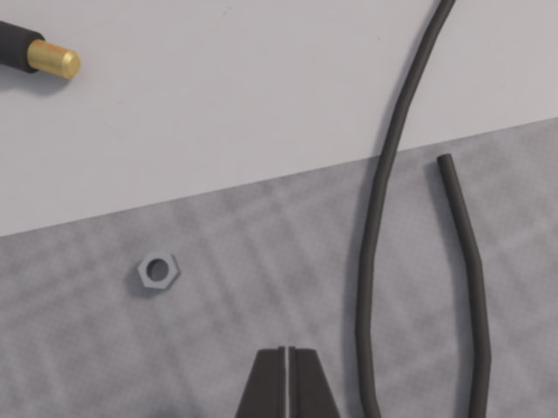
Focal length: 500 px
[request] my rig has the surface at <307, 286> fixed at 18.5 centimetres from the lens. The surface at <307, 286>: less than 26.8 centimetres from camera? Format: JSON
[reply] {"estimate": true}
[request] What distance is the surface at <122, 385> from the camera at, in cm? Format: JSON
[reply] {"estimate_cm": 18.1}
